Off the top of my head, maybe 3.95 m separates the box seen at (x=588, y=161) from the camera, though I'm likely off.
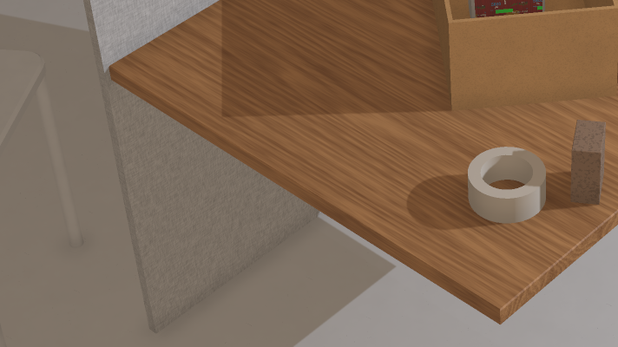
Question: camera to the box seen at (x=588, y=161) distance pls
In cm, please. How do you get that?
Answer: True size ≈ 4.5 cm
Edges: (571, 161), (603, 162)
Size in the image = √((603 - 571)² + (162 - 161)²) = 32 px
Focal length ≈ 1650 px
Depth = focal length · true size / size in the image = 1650 · 4.5 / 32 = 232.0 cm
